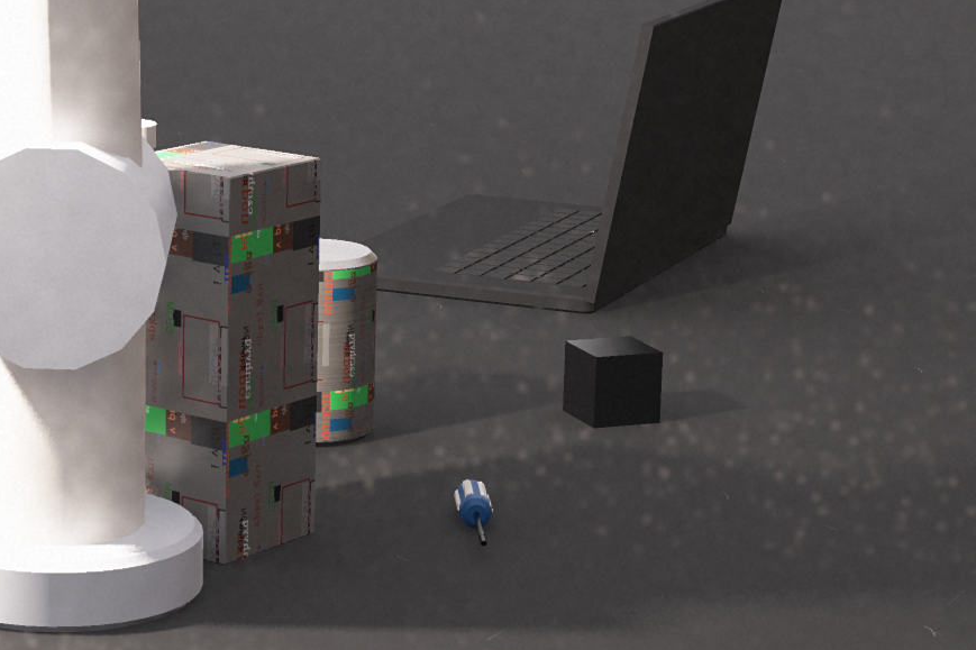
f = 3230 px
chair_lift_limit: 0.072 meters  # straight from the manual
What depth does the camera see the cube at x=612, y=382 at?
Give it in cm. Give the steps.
Real size ≈ 5.8 cm
Endpoints: (564, 382), (660, 382)
Size in pixels = 660 - 564 = 96 px
Distance from the camera = focal length · real size / size in pixels = 3230 · 5.8 / 96 = 195.1 cm
